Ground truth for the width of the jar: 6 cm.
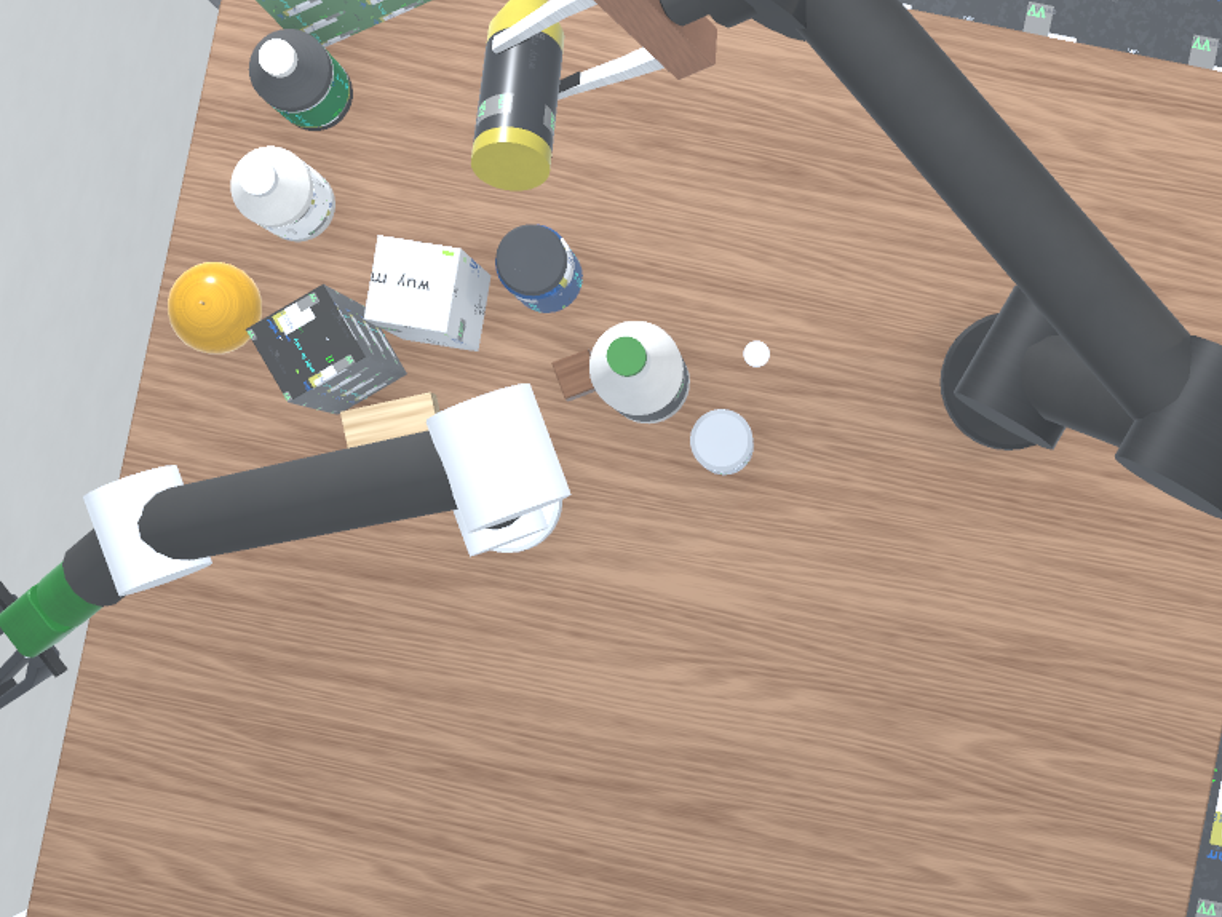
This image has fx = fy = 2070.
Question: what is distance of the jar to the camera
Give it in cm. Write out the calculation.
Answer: Actual size = 6.0 cm (given)
Opposite edges: (513, 294), (565, 242)
Apparent size = sqrt((565 - 513)^2 + (294 - 242)^2) = 74 px
Depth = focal length * actual size / apparent size = 2070 * 6.0 / 74 = 167.8 cm
